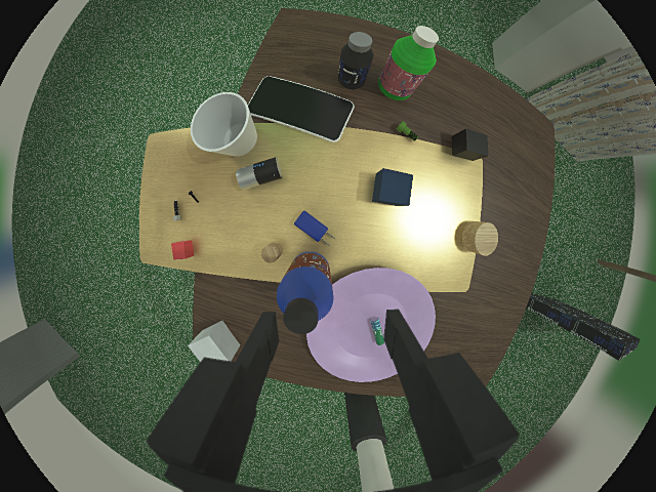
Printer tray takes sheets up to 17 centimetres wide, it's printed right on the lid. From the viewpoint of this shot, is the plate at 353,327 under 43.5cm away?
yes
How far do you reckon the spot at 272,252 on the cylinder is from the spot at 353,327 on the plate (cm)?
18.2cm
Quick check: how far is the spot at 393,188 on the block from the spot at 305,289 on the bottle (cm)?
18cm
